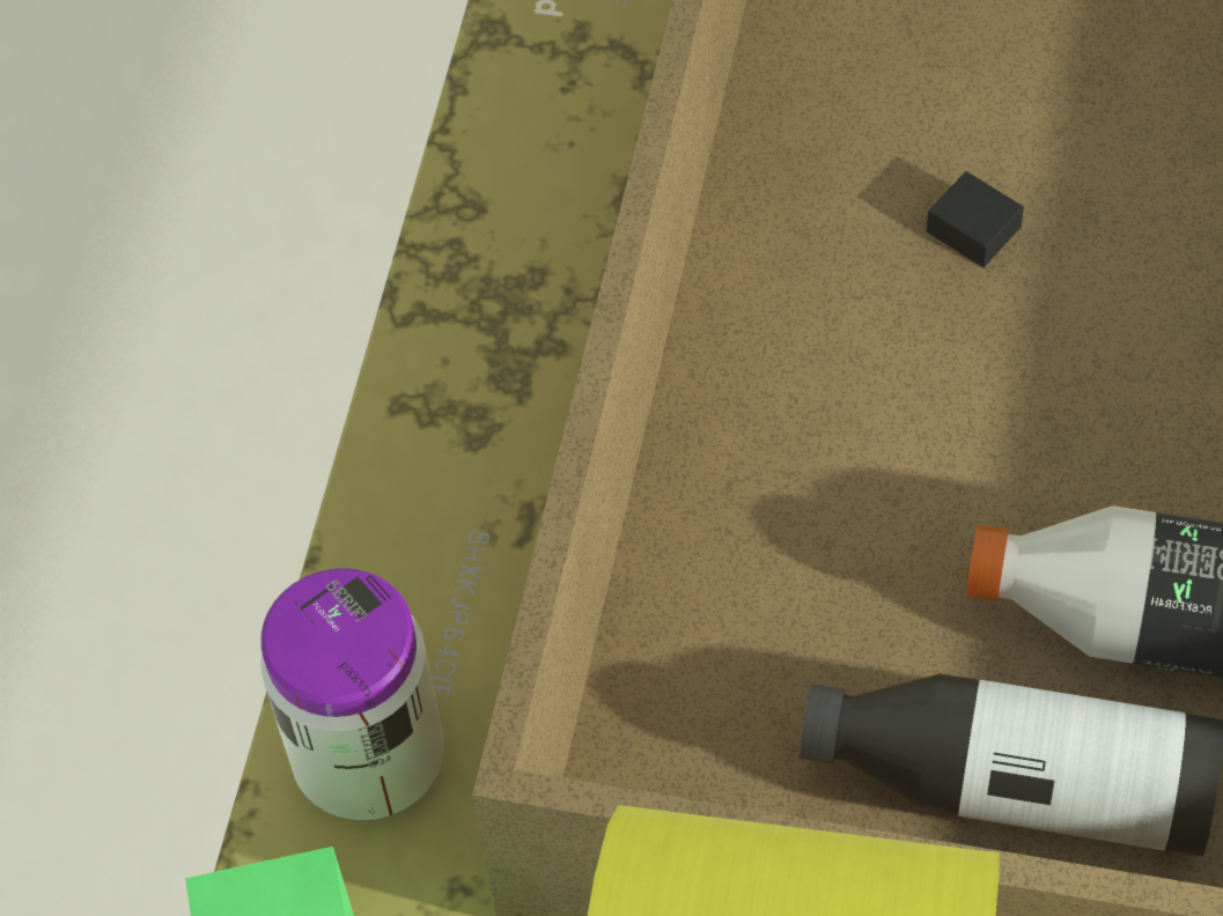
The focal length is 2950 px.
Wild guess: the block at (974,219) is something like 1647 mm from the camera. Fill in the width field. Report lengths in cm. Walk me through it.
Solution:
Distance ≈ 130.2 cm
Edge pixels: (941, 197), (1008, 240)
Span in pixels = √((1008 − 941)² + (240 − 197)²) = 80 px
Physical span = distance × span in pixels ÷ focal length = 130.2 × 80 ÷ 2950 = 3.5 cm
